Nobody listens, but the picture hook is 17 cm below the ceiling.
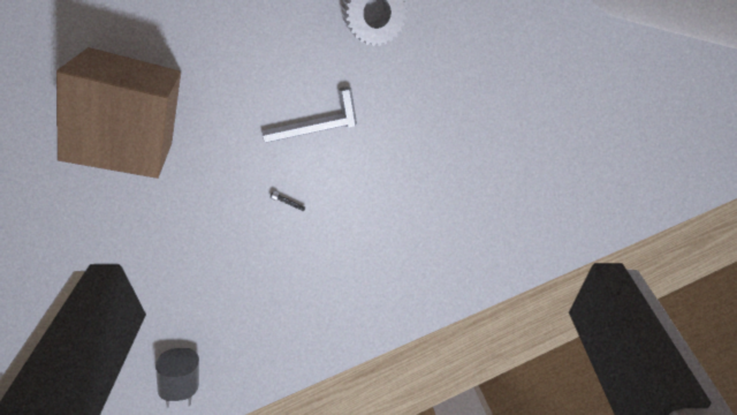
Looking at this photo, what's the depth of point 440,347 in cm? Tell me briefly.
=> 32cm, roughly.
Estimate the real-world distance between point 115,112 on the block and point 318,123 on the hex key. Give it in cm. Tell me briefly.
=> Close to 8.2cm.
